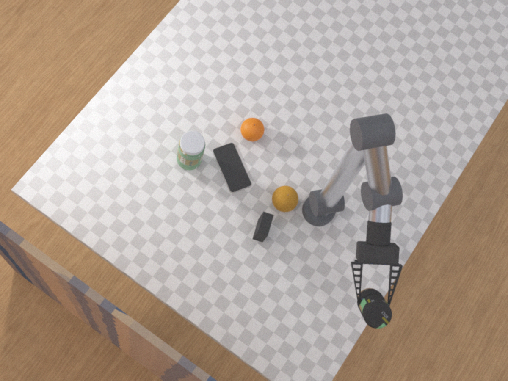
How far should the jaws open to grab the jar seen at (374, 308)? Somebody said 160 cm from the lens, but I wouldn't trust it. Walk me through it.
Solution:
Depth: about 176.8 cm
Endpoints: (361, 314), (386, 302)
Apparent size = sqrt((386 - 361)^2 + (314 - 302)^2) = 28 px
Focal length: about 710 px
Physical size = depth * apparent size / focal length = 176.8 * 28 / 710 = 7.0 cm
